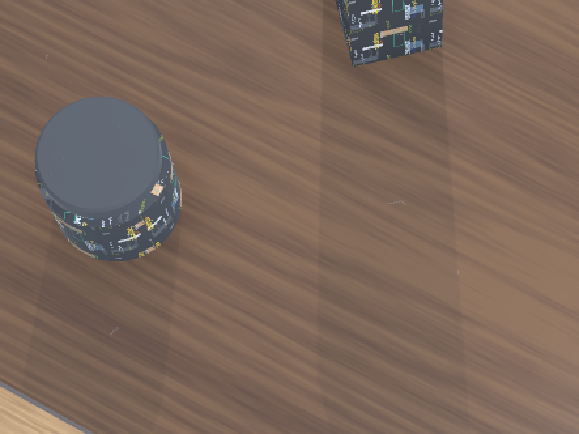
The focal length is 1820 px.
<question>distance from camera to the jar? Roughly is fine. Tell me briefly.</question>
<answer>In camera coordinates, the jar has a depth of 115cm.</answer>
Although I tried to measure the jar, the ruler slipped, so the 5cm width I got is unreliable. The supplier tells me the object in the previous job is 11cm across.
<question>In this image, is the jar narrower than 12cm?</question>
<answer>Yep</answer>
